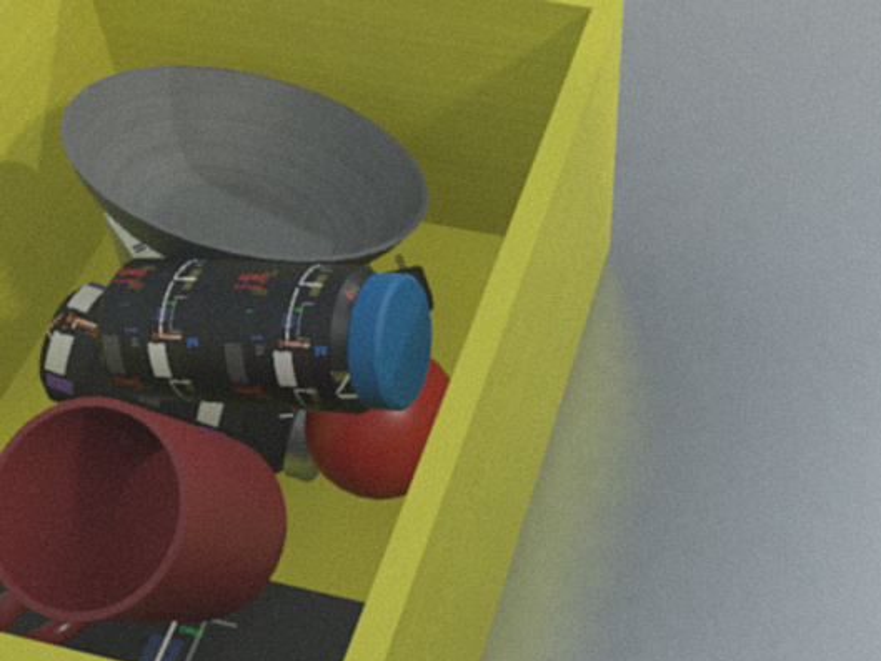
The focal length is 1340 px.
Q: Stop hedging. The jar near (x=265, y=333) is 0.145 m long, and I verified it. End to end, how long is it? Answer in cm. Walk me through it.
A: True size ≈ 14.5 cm (from the question)
Answer: 14.5 cm
